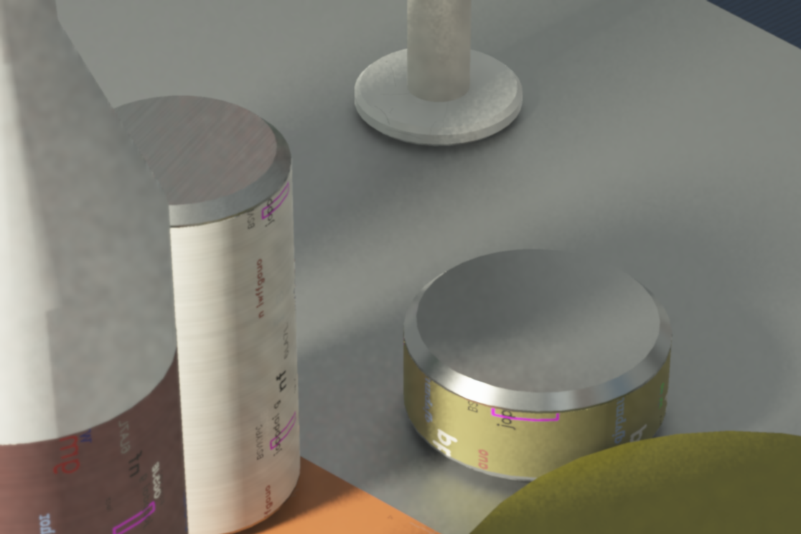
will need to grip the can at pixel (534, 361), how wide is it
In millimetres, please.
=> 83
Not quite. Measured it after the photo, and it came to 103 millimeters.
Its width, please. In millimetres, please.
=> 103
